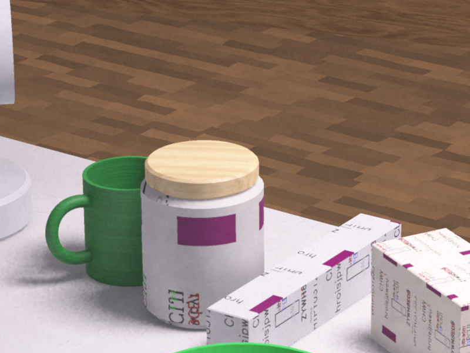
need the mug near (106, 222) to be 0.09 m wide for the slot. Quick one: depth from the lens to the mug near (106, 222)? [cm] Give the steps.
True size ≈ 7.0 cm
Edge pixels: (48, 218), (141, 221)
Apparent size = sqrt((141 - 48)^2 + (221 - 218)^2) = 93 px
Focal length ≈ 2590 px
Distance = focal length * true size / apparent size = 2590 * 7.0 / 93 = 194.9 cm
